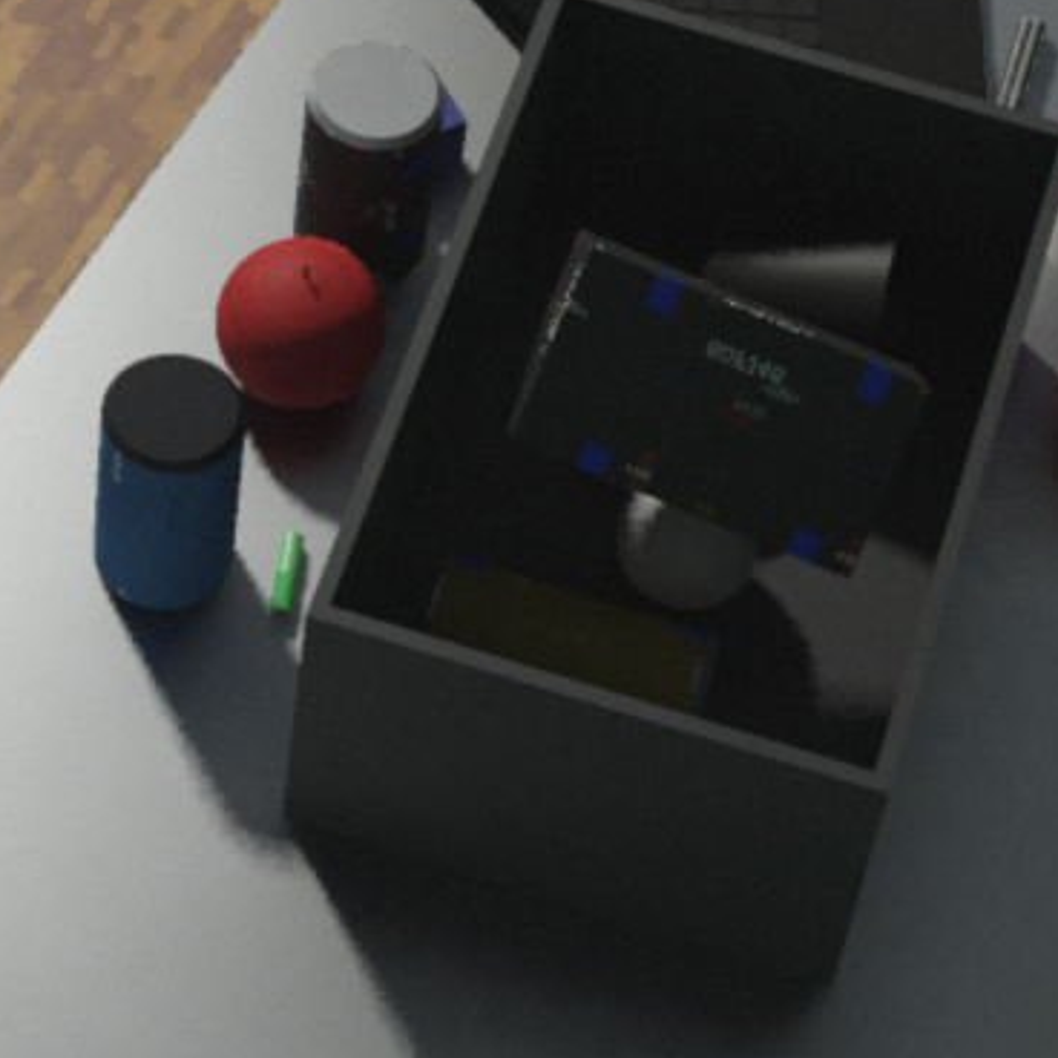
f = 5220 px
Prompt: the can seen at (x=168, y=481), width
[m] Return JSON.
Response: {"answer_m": 0.06}

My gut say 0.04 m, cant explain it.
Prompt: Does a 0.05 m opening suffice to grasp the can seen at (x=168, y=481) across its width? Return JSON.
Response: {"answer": false}

